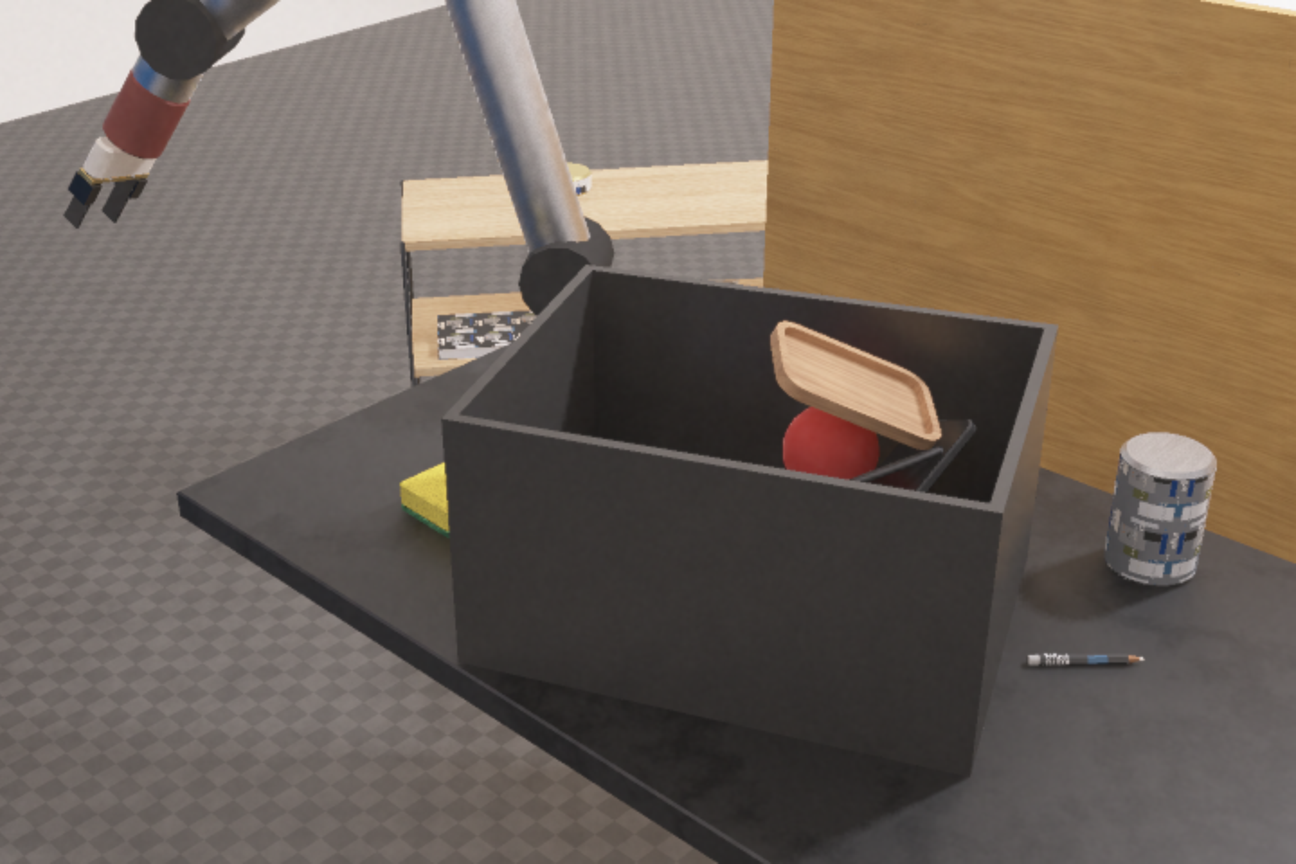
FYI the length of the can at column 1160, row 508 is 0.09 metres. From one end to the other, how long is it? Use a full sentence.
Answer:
The longest visible dimension of the can at column 1160, row 508 is 0.09 metres.
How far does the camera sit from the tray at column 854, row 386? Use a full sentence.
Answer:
Along the camera's viewing axis, the tray at column 854, row 386 is 0.92 metres out.
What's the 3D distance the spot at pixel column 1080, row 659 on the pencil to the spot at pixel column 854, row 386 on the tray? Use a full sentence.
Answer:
The distance from the spot at pixel column 1080, row 659 on the pencil to the spot at pixel column 854, row 386 on the tray is 0.2 metres.
